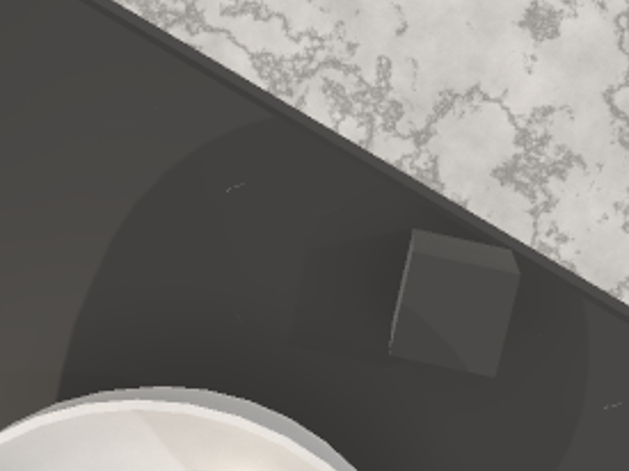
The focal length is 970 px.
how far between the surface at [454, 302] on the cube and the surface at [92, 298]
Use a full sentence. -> From the surface at [454, 302] on the cube to the surface at [92, 298] it is 0.131 metres.
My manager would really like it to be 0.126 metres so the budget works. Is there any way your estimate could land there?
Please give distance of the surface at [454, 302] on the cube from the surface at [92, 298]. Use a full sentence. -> The segment joining the surface at [454, 302] on the cube and the surface at [92, 298] has a length of 0.131 metres.
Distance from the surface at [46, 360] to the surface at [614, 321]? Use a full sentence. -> The 3D distance between the surface at [614, 321] and the surface at [46, 360] comes to 0.201 metres.
